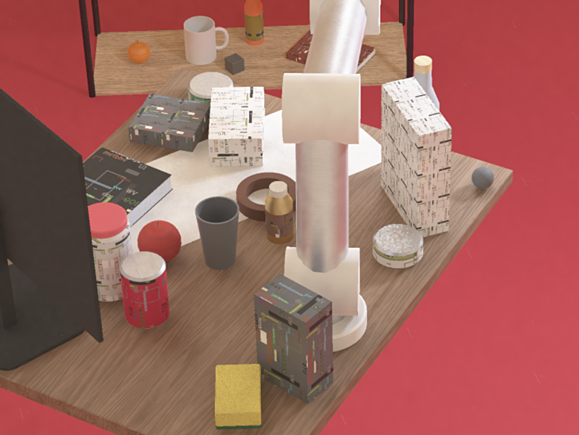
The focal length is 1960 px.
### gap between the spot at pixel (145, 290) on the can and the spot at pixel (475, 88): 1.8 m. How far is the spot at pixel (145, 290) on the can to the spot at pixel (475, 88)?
1.8 m.

